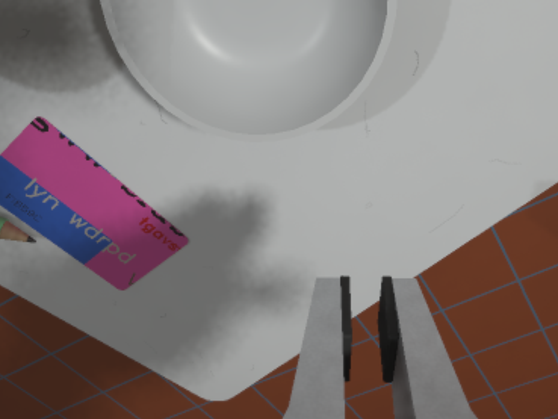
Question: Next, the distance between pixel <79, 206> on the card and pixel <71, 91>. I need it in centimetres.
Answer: Around 5.7 cm.

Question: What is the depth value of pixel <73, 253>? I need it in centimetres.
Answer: I'd say 27.2 cm.

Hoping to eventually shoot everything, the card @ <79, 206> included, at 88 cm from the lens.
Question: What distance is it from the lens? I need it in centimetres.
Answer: Around 25.5 cm.

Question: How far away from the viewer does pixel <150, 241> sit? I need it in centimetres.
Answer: 26.5 cm.

